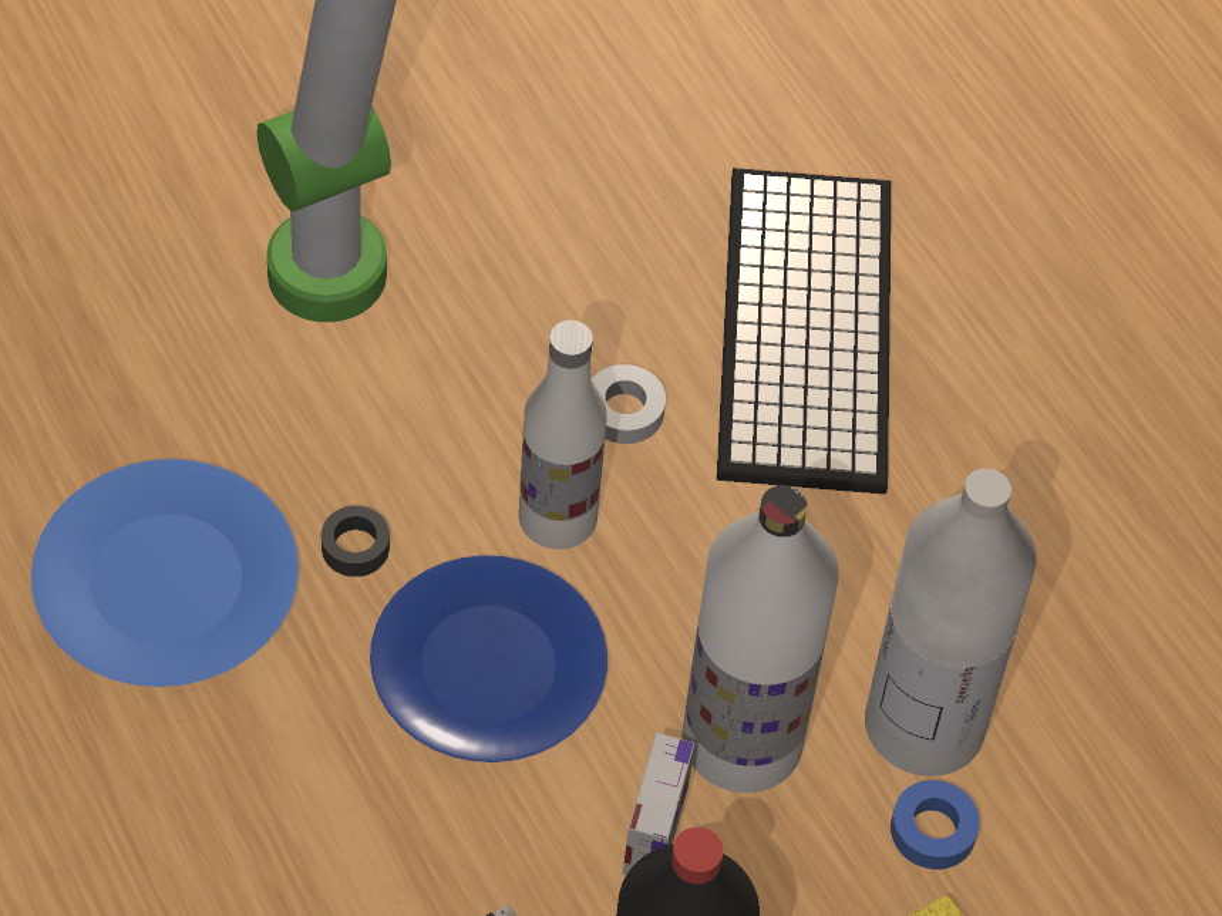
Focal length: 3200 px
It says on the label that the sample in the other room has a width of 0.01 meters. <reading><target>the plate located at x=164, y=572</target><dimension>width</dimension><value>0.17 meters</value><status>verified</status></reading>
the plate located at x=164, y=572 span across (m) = 0.17
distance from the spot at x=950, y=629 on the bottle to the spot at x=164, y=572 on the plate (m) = 0.52
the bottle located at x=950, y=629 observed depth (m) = 1.85
